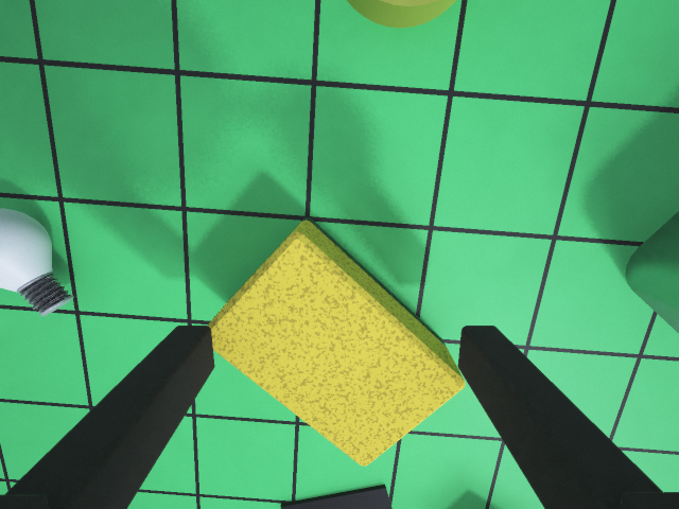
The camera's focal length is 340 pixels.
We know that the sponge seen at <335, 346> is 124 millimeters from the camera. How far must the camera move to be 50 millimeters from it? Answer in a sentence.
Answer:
That would be 74 millimeters.
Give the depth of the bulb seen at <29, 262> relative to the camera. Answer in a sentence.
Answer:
The depth of the bulb seen at <29, 262> is 132 millimeters.
